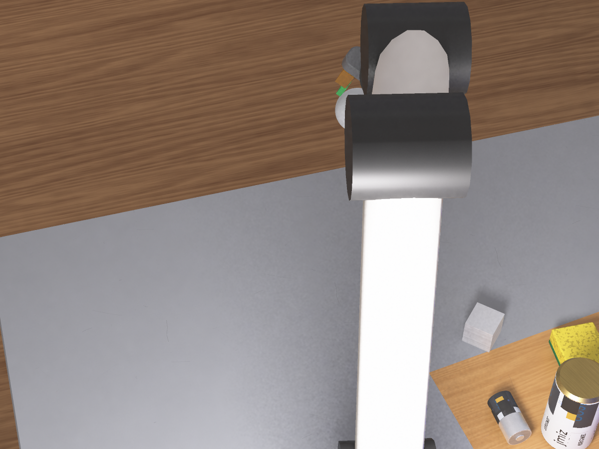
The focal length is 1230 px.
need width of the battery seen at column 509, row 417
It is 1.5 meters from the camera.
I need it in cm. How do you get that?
Distance from the camera = 150.0 cm (from the question)
Endpoints: (497, 423), (520, 411)
Size in the image = √((520 - 497)² + (423 - 411)²) = 26 px
Actual size = distance from the camera · size in the image / focal length = 150.0 · 26 / 1230 = 3.2 cm
